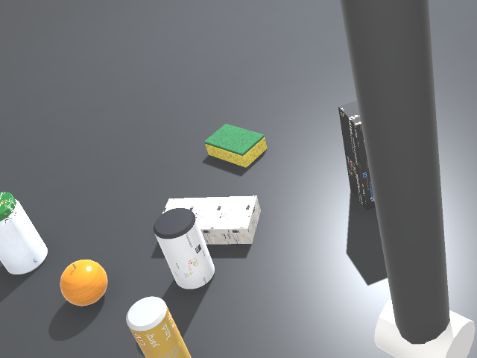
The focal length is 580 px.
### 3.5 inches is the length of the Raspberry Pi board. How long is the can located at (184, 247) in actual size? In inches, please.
5.2

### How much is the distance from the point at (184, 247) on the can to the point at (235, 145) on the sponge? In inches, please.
13.3

